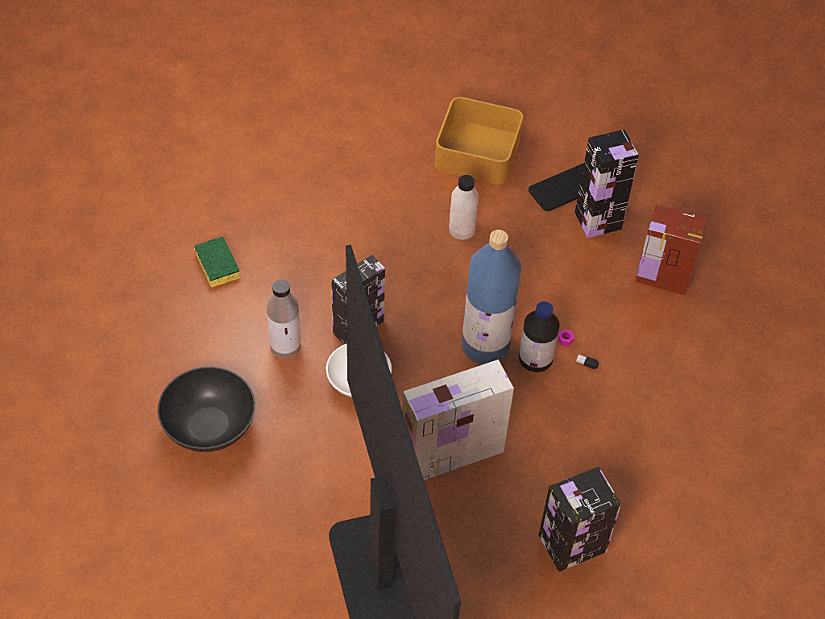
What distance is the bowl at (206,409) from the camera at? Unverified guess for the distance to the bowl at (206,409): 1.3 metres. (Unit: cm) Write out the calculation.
Actual span ≈ 16.7 cm
Edge pixels: (157, 409), (254, 409)
Span in the image = 254 − 157 = 97 px
Focal length ≈ 1430 px
Depth = focal length × actual span ÷ span in the image = 1430 × 16.7 ÷ 97 = 246.2 cm
